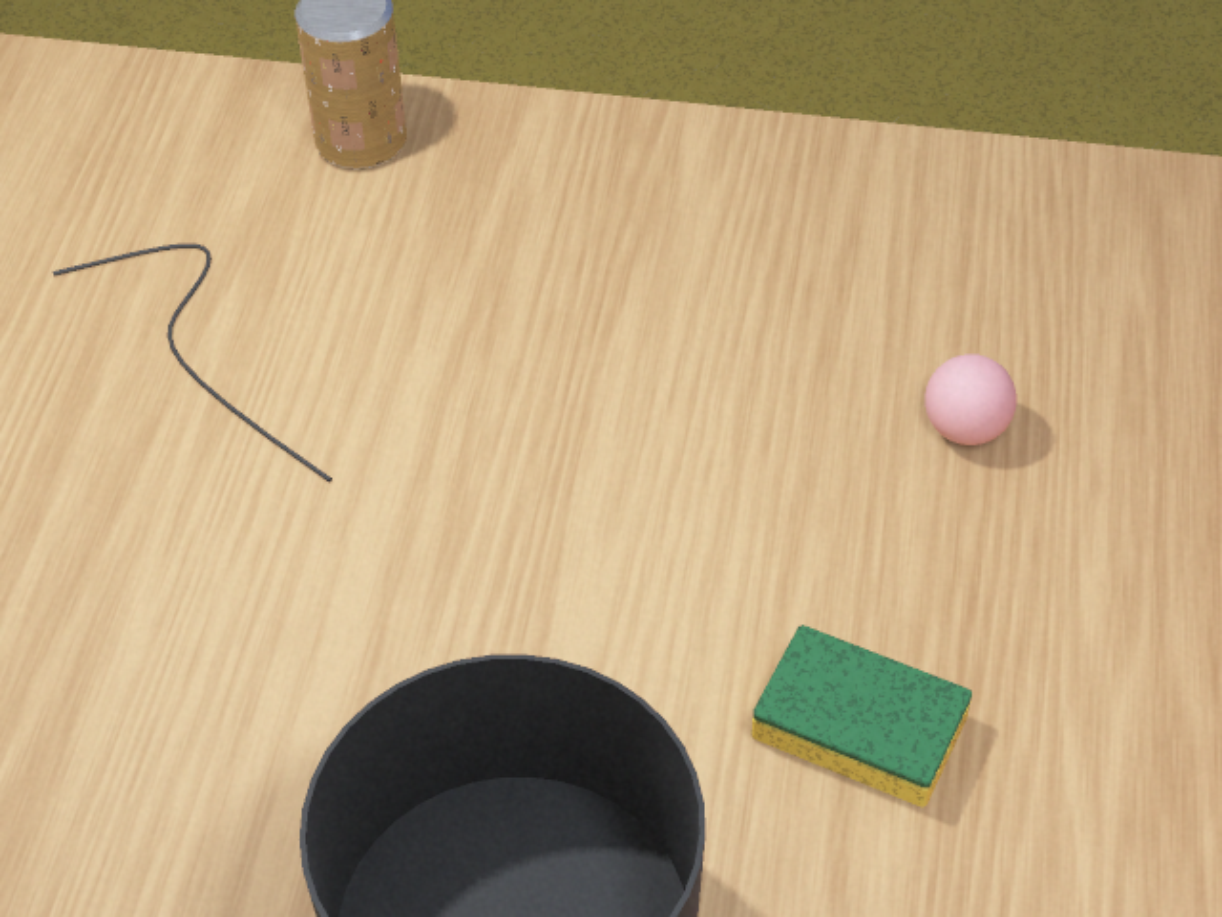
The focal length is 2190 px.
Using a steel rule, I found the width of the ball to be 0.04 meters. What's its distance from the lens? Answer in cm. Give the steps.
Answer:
Actual span ≈ 4.0 cm (as stated)
Edge pixels: (930, 420), (1010, 379)
Span in pixels = √((1010 - 930)² + (420 - 379)²) = 90 px
Distance from the camera = focal length · actual span / span in pixels = 2190 · 4.0 / 90 = 97.3 cm
